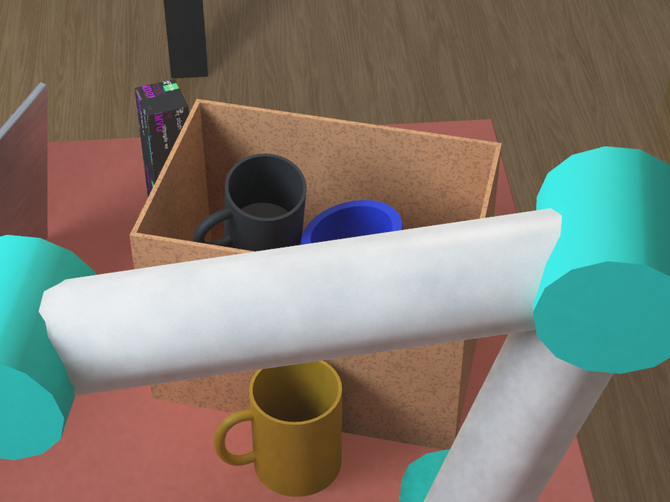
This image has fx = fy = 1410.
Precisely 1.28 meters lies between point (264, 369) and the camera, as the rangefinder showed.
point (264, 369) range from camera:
1.28 meters
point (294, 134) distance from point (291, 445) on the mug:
0.31 meters
